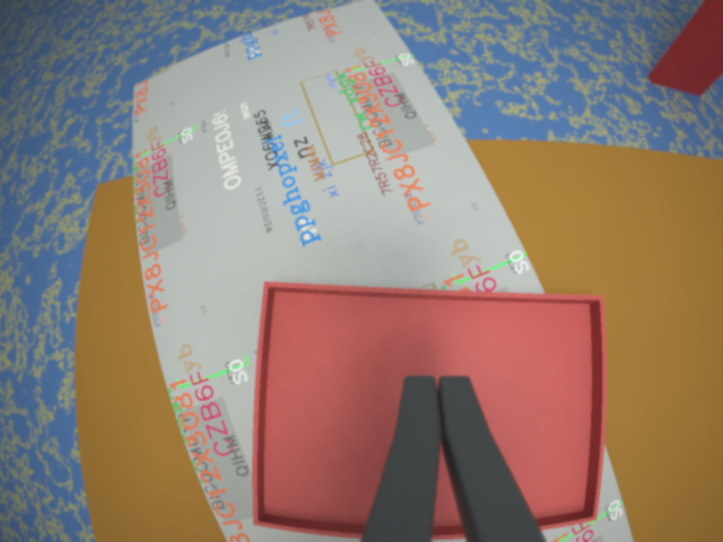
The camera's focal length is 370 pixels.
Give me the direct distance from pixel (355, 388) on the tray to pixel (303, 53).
About 248 mm, straight-line.

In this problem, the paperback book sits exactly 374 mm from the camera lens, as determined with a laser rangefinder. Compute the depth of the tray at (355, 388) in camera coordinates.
Approximately 188 mm.

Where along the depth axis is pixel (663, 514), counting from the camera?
That's 151 mm.

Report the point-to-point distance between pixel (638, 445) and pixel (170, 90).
Estimated: 435 mm.

